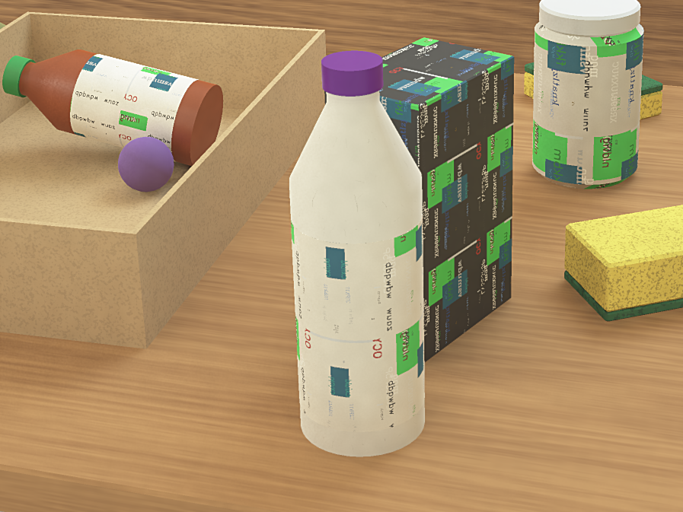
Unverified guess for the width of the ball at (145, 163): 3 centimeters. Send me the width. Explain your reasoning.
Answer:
Depth ≈ 107.0 cm
Endpoints: (118, 164), (173, 164)
Size in the image = 173 − 118 = 55 px
Focal length ≈ 1500 px
Real size = depth × size in the image / focal length = 107.0 × 55 / 1500 = 3.9 cm
